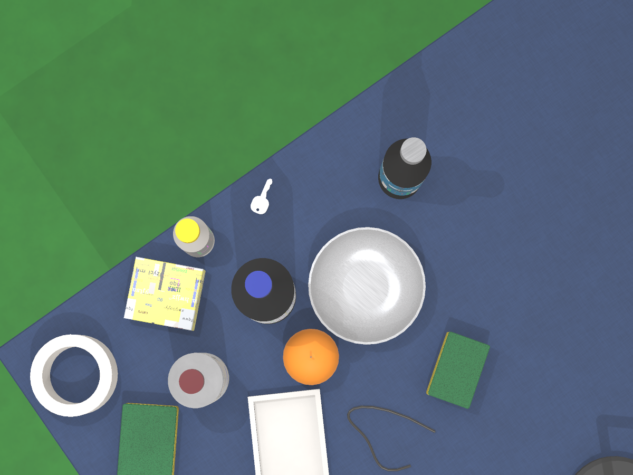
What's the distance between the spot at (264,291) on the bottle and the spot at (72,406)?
Estimated: 0.39 meters.
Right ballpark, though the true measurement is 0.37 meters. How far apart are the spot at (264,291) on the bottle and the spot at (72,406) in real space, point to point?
The stated value is 0.37 meters.
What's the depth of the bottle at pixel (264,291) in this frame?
That's 1.29 meters.
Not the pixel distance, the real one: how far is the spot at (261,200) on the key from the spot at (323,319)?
It comes to 0.18 meters.
